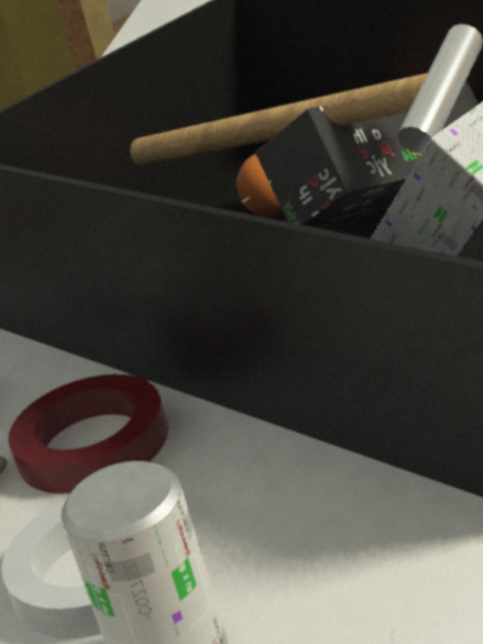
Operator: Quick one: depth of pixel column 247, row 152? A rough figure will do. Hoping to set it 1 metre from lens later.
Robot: about 1.4 metres
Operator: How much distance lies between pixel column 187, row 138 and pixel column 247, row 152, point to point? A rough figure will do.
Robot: about 0.27 metres
